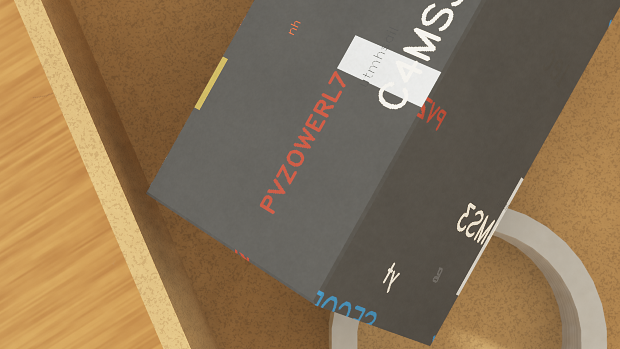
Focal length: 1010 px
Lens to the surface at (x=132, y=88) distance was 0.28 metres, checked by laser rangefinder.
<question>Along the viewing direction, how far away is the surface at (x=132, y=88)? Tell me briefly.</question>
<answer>0.28 metres, going by the figure you gave.</answer>
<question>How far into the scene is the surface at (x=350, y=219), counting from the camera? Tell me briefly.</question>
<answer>0.197 metres from the camera.</answer>
